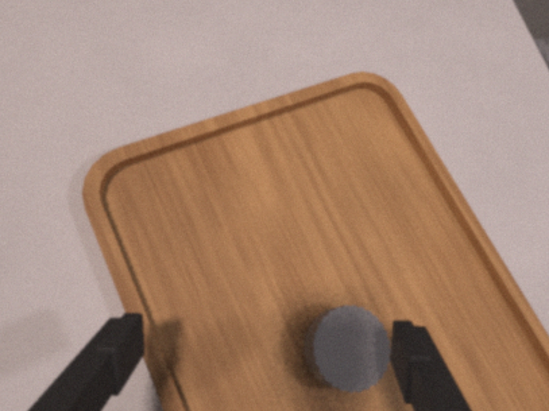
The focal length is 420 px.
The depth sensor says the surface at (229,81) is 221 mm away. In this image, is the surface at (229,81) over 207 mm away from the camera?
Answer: Yes.
